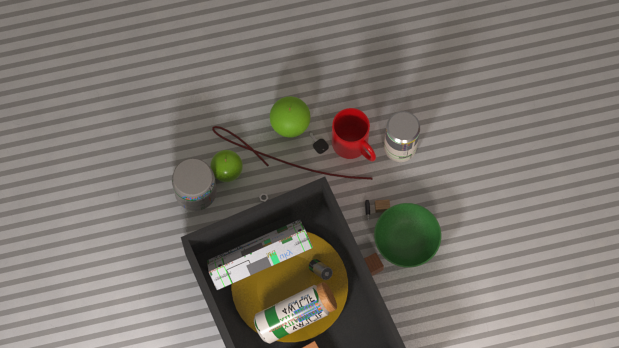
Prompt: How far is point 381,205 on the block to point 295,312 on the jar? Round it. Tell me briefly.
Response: Approximately 30cm.

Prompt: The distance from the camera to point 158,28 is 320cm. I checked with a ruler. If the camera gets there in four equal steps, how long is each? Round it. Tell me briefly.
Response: That would be 80cm.

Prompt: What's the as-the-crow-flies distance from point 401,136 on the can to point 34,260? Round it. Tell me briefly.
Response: 75cm

